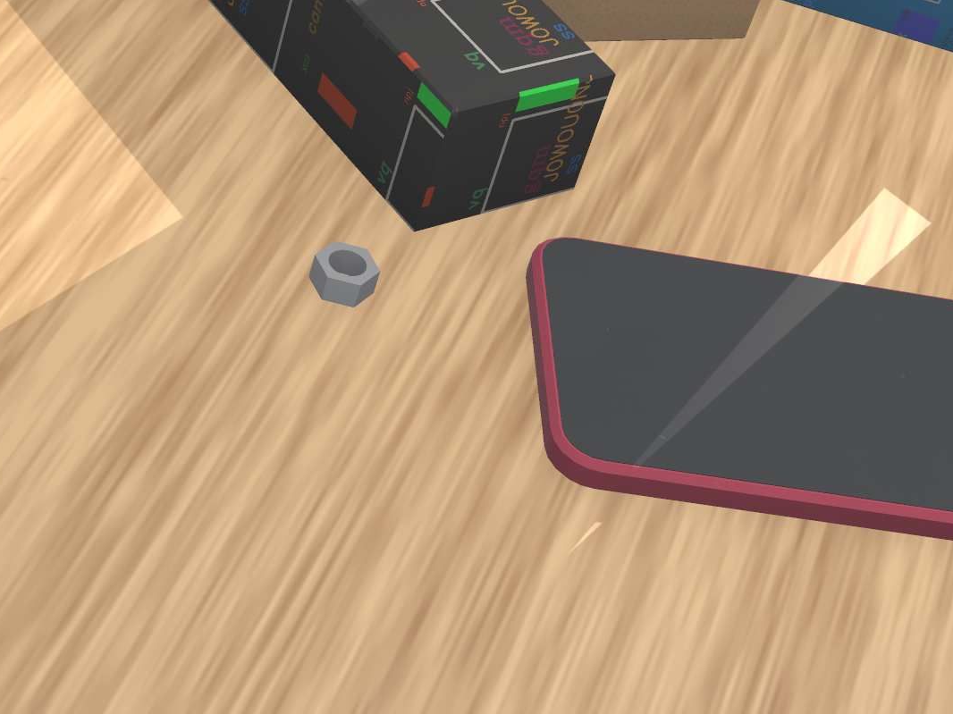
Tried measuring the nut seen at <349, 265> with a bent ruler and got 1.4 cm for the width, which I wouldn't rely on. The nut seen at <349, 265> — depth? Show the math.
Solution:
True span: about 1.4 cm
Edges: (312, 266), (375, 282)
Span in the image = sqrt((375 - 312)^2 + (282 - 266)^2) = 65 px
Focal length: about 2530 px
Distance from the camera = focal length * true span / span in the image = 2530 * 1.4 / 65 = 54.5 cm
